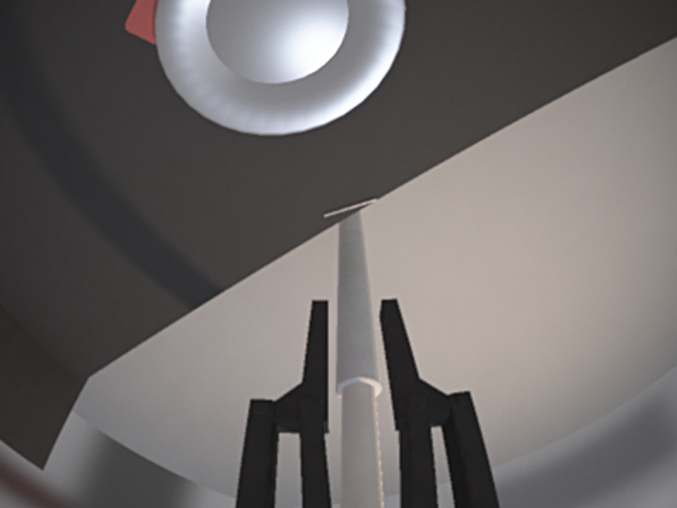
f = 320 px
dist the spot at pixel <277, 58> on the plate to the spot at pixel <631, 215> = 189.2 cm.
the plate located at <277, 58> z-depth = 29.2 cm.
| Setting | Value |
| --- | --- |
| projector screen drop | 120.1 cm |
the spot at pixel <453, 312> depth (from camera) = 155.6 cm.
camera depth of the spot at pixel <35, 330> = 57.8 cm.
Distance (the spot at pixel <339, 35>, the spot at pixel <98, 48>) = 30.7 cm.
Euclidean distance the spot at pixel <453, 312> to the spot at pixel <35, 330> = 172.2 cm.
